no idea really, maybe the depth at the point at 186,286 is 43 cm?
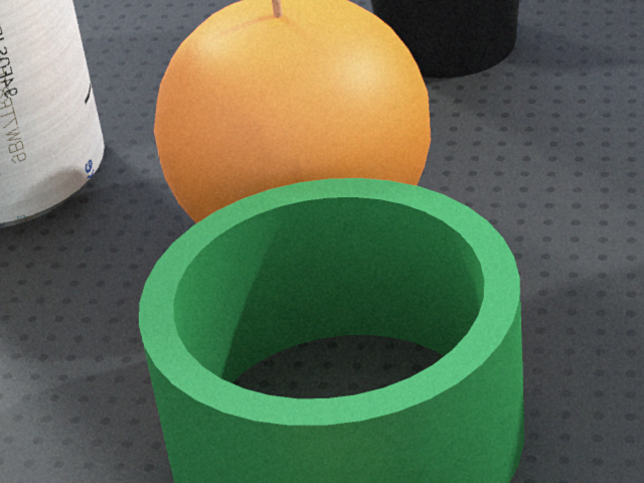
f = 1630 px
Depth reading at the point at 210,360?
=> 43.2 cm
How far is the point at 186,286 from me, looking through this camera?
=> 41.1 cm
